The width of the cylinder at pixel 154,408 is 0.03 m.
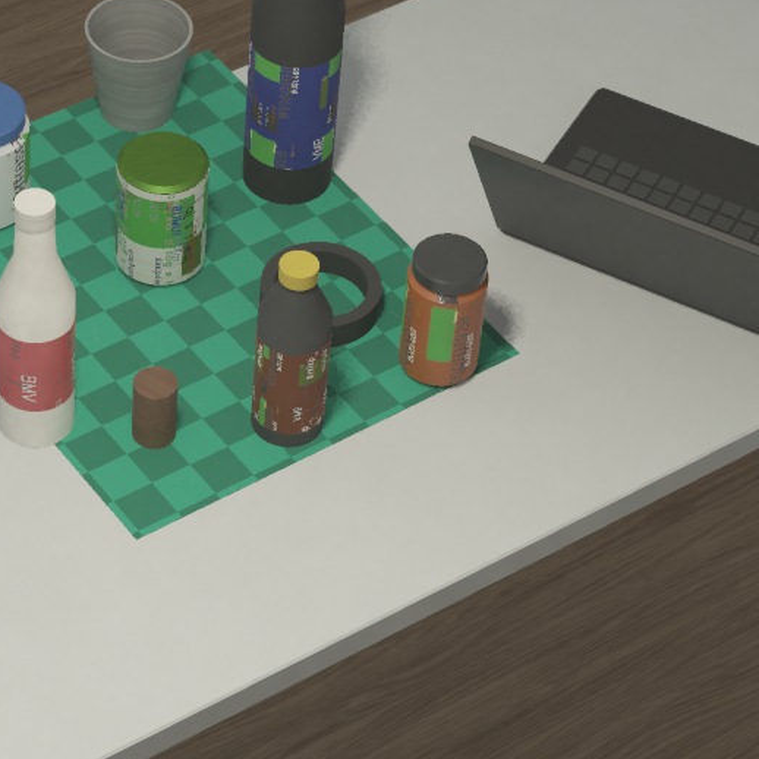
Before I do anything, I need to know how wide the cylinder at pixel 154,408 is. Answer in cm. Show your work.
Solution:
True size = 3.0 cm, as given
Answer: 3.0 cm
